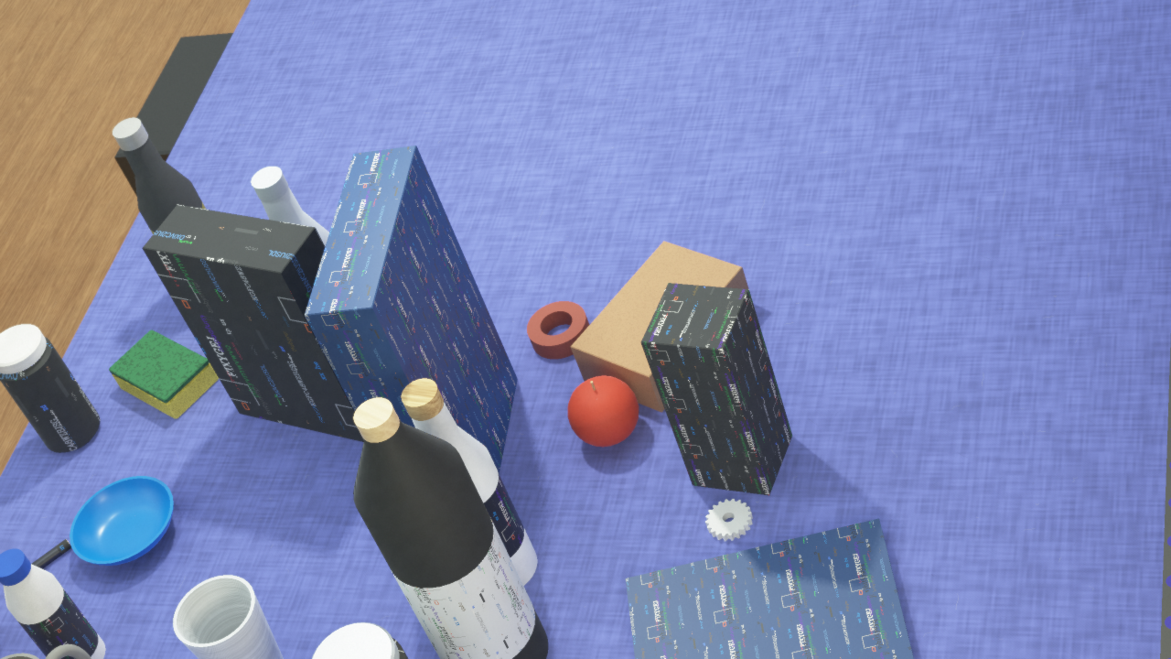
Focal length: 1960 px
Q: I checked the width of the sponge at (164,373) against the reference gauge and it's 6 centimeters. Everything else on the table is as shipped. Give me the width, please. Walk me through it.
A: Real size ≈ 6.0 cm (given)
No estimate is needed, so the answer is 6.0 cm.
